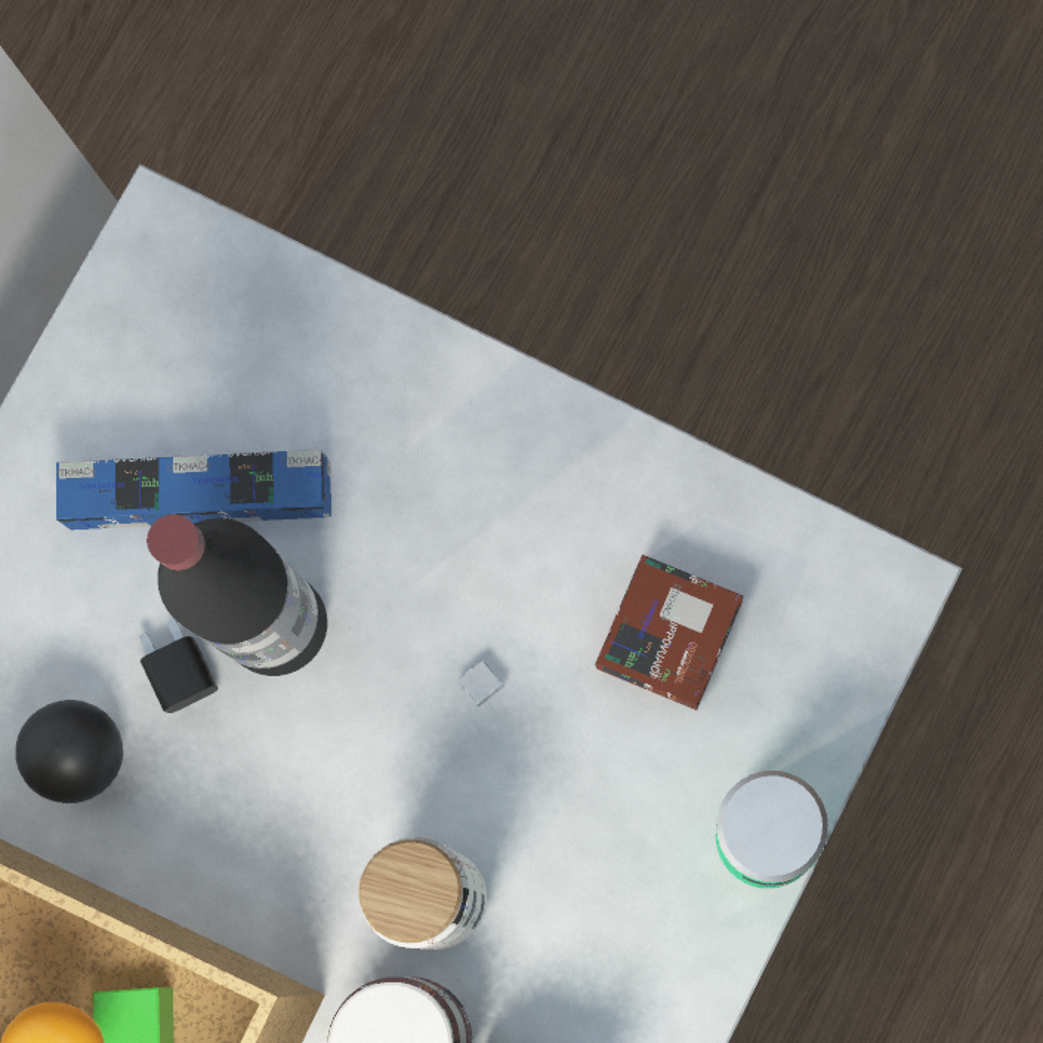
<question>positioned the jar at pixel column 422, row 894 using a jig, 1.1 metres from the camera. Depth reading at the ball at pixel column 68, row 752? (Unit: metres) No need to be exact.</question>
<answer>1.2 metres.</answer>
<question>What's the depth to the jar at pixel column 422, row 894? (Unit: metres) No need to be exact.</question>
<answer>1.1 metres.</answer>
